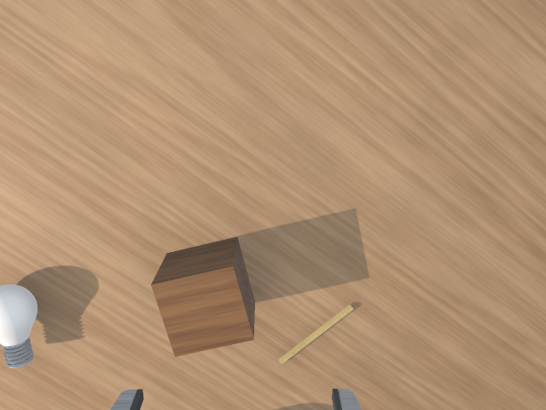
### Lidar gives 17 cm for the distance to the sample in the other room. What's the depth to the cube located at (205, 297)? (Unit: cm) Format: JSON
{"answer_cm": 28.4}

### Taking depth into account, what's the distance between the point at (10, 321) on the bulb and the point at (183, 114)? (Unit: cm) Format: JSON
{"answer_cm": 16.7}

